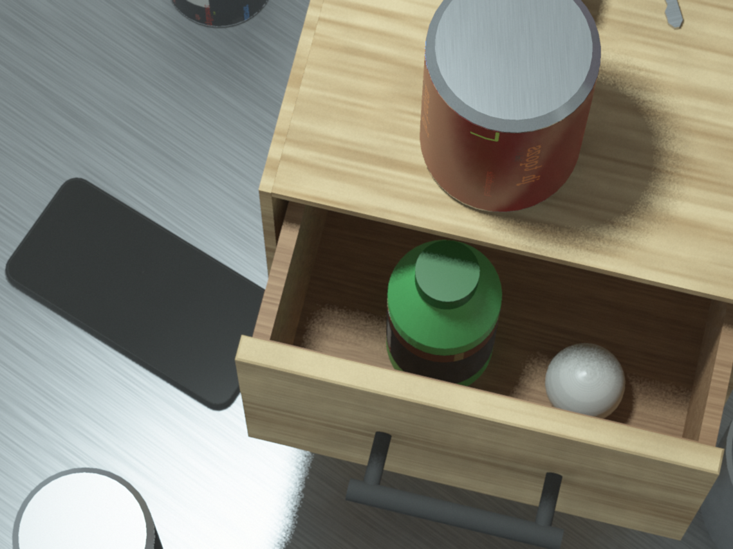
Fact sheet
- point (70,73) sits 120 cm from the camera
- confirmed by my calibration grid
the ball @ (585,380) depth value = 99 cm
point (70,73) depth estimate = 120 cm
